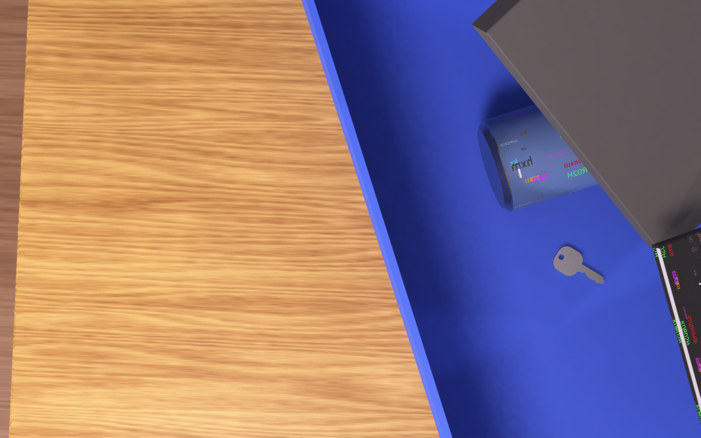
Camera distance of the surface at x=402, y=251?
33.4 inches.

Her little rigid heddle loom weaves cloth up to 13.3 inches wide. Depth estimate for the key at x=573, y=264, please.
33.3 inches.

